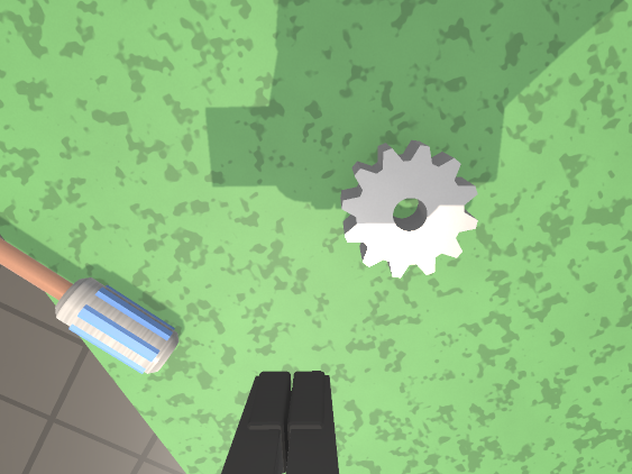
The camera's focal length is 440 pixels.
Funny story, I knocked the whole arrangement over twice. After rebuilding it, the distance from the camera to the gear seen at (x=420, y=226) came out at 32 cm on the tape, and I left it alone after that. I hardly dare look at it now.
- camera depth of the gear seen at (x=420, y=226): 32 cm
